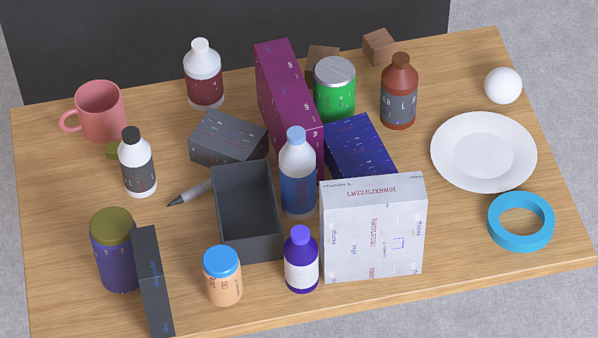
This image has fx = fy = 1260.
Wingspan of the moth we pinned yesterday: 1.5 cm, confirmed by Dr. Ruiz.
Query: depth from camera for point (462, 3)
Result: 344 cm.
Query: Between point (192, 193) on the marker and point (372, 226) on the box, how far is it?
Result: 36 cm.
